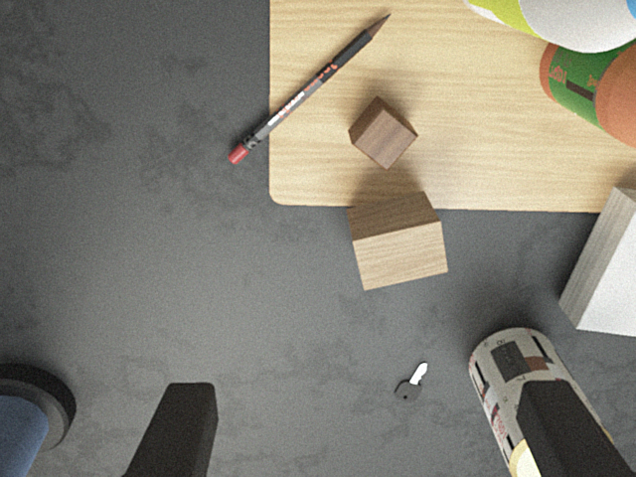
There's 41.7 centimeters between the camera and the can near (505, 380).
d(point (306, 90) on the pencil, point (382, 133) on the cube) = 5.7 centimeters.
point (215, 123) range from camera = 36.7 centimeters.
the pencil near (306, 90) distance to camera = 34.8 centimeters.
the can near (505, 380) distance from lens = 41.7 centimeters.
